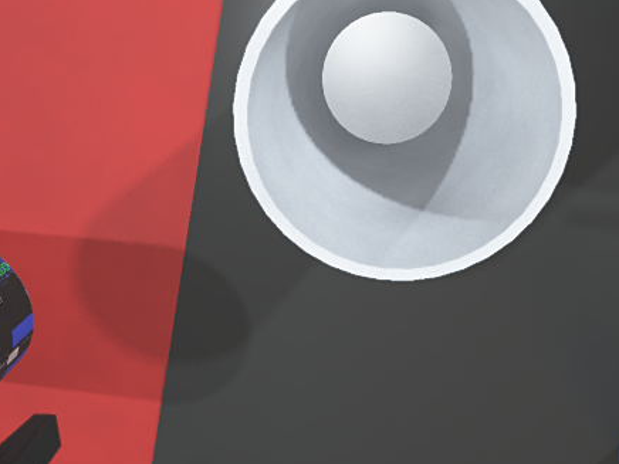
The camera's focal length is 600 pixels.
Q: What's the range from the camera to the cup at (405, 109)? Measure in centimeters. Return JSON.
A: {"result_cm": 23}
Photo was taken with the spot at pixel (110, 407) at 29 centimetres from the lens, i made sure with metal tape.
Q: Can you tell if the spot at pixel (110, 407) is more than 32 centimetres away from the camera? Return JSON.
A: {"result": false}
